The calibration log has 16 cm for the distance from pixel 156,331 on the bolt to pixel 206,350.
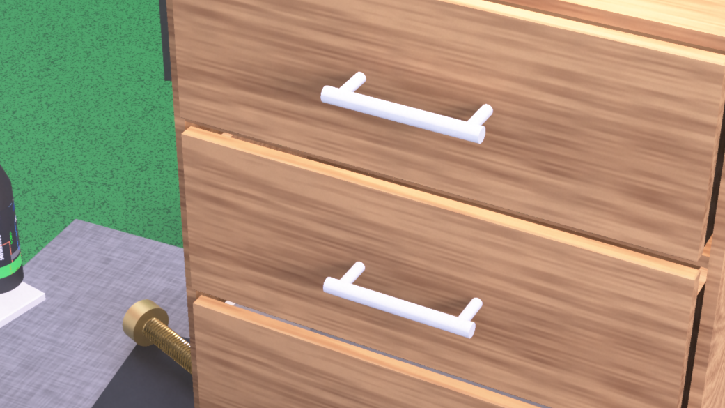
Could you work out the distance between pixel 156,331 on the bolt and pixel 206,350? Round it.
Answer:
16 cm
